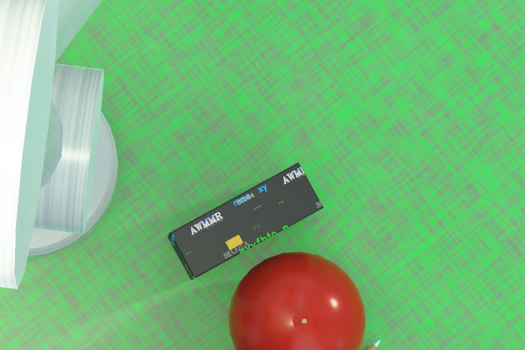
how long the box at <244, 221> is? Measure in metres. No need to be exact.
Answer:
0.08
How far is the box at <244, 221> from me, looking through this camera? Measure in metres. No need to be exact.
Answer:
0.93
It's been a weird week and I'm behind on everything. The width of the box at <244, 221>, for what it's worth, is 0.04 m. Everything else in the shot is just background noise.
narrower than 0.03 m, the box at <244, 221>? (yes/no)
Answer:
no
